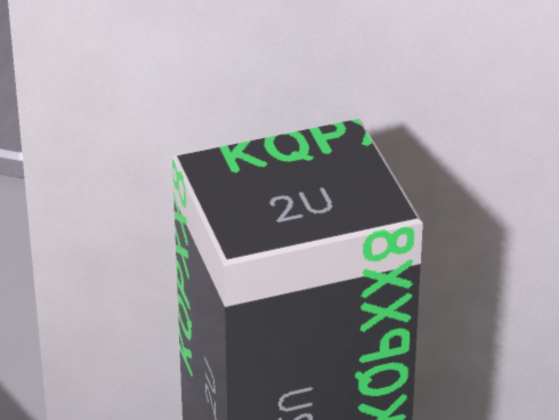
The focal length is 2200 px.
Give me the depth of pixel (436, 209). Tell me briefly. About 21.7 inches.
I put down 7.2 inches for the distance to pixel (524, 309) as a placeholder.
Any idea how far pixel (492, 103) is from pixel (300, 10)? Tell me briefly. ~2 inches
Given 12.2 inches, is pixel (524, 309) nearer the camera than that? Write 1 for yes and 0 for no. 0
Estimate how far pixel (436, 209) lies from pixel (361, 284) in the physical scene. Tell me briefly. I get 3.3 inches.
